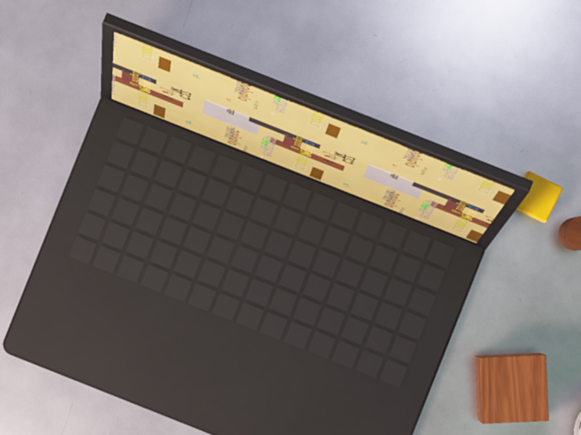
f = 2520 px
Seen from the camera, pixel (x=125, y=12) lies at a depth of 1.9 metres.
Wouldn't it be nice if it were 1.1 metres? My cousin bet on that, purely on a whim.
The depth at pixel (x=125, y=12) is 1.9 metres.
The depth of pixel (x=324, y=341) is 1.9 metres.
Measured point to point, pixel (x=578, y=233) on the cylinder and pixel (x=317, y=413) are 0.2 metres apart.
